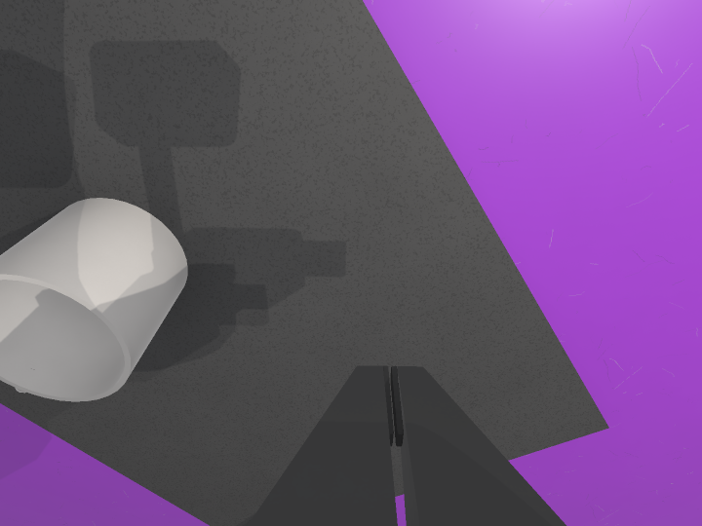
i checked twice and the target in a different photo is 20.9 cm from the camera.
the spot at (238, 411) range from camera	35.5 cm
